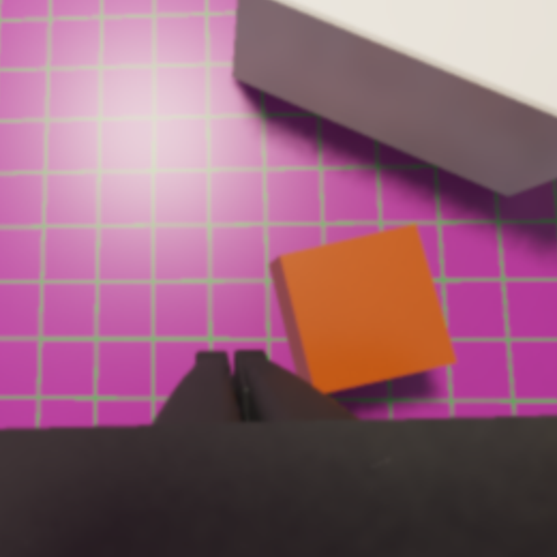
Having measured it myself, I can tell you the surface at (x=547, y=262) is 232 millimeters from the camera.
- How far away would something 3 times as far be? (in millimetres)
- 696 millimeters.
